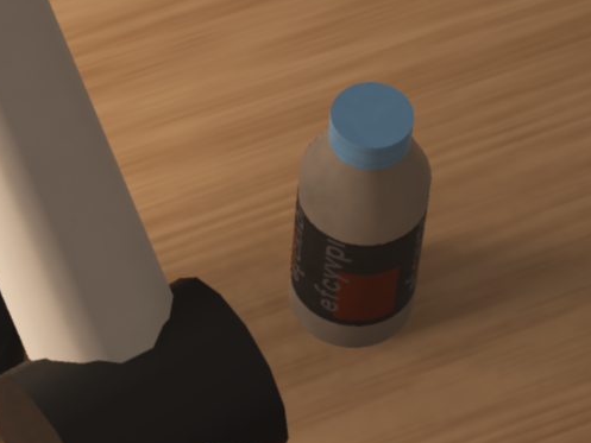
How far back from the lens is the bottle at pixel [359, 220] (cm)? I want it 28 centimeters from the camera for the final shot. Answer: approximately 111.9 centimeters
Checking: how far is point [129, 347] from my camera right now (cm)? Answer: approximately 87.6 centimeters
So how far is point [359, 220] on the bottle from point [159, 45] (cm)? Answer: approximately 18.3 centimeters
